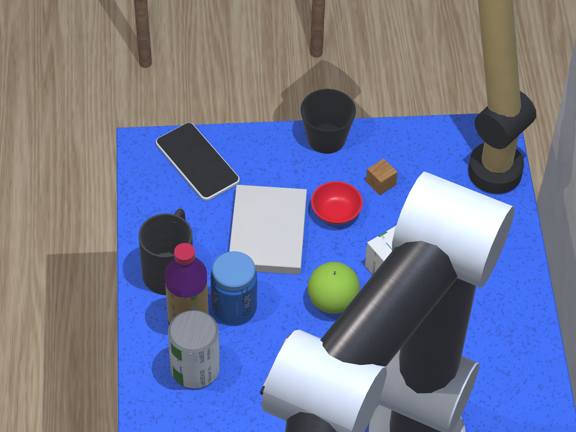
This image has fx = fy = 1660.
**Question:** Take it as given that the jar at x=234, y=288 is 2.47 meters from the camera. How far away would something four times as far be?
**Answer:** 9.88 meters

